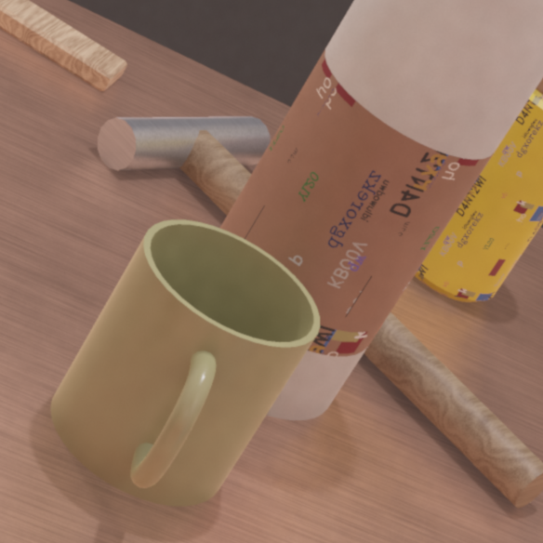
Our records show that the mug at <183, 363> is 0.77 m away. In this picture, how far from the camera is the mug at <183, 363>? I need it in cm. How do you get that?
Distance from the camera = 77.0 cm (your figure)
Answer: 77.0 cm
